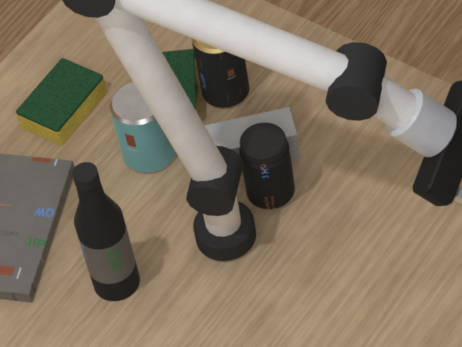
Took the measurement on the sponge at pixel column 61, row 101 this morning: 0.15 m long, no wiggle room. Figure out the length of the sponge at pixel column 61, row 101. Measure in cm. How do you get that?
True span ≈ 15.0 cm, as given
So the length is 15.0 cm.
